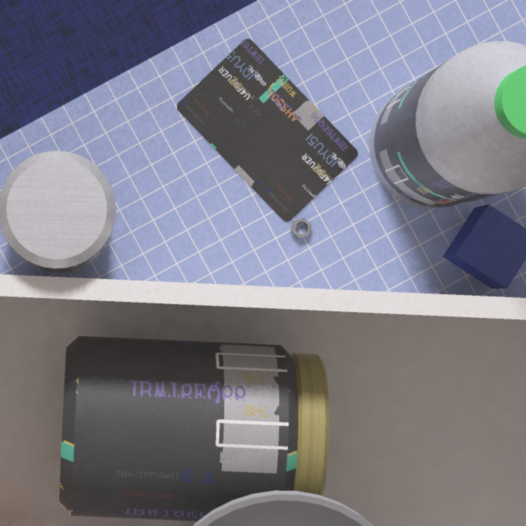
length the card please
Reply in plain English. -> Approximately 86 mm.
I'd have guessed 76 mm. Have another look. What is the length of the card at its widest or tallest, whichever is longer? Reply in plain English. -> Roughly 86 mm at its longest.
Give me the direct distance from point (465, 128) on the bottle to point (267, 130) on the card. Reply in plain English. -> I get 177 mm.
